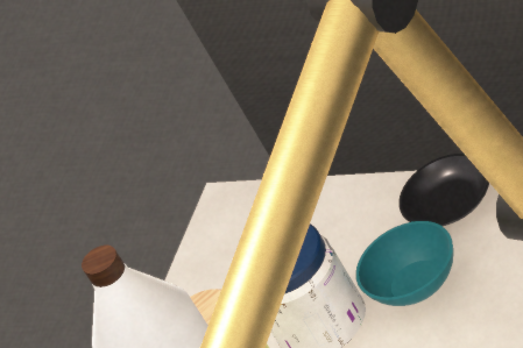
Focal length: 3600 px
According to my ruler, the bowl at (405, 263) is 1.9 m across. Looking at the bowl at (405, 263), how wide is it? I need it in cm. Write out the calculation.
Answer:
1.9 m can't be right, so I'll go by the picture.
Depth ≈ 311.8 cm
Edges: (360, 288), (451, 242)
Size in pixels = sqrt((451 - 360)^2 + (288 - 242)^2) = 102 px
Physical size = depth * size in pixels / focal length = 311.8 * 102 / 3600 = 8.8 cm
